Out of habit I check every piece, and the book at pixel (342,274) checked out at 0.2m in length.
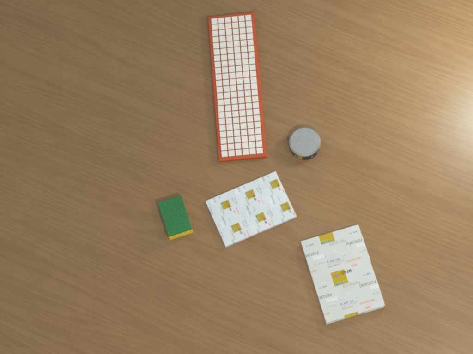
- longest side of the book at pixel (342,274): 0.2m
